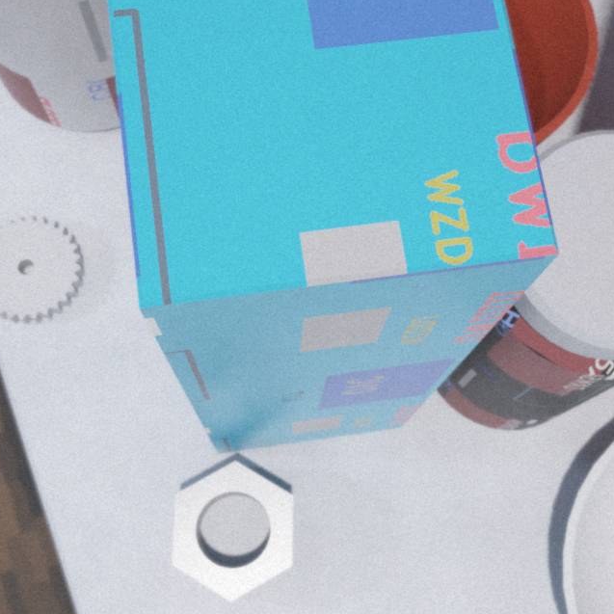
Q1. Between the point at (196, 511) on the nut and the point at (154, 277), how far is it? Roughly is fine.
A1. 19 cm.

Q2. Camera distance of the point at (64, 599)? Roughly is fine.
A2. 109 cm.

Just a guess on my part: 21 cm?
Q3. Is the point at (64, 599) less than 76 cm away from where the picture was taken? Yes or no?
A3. No.

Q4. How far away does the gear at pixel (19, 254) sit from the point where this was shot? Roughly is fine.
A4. 36 cm.

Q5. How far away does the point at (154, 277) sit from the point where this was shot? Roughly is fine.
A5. 15 cm.

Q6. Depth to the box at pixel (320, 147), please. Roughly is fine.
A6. 16 cm.

